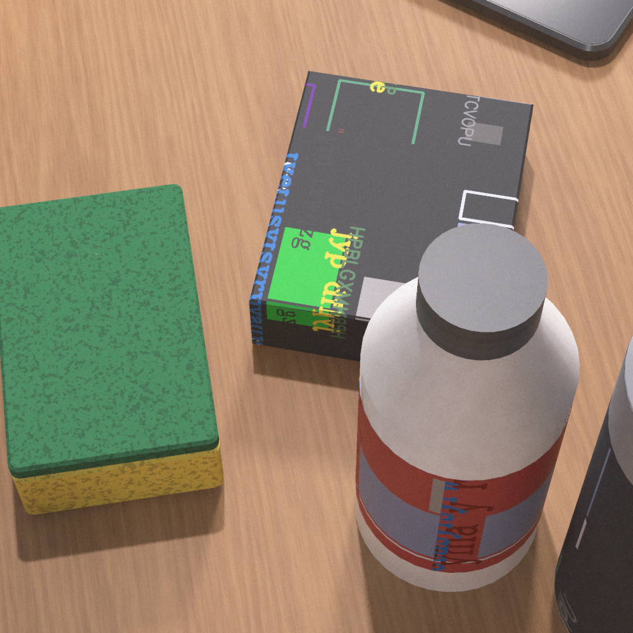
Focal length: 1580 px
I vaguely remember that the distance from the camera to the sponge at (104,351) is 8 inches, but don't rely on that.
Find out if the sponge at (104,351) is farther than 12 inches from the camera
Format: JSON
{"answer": true}
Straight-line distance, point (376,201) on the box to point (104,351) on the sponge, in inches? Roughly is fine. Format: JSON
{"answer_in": 4}
